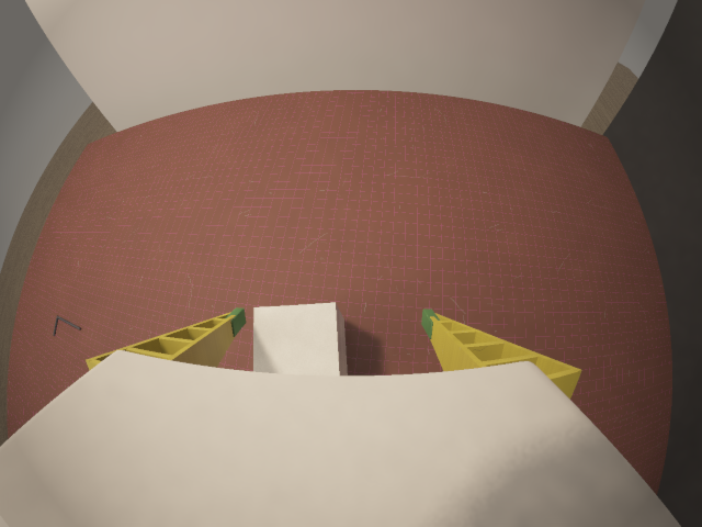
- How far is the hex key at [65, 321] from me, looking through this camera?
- ~21.3 cm.
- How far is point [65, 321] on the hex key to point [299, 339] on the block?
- ~34.5 cm.
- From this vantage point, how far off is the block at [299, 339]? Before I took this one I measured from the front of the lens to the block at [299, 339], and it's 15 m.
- Roughly 14.9 cm. The 15 m figure must have the wrong number or unit.
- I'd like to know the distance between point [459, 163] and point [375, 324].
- ~17.8 cm.
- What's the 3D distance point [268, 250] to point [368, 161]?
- ~12.7 cm.
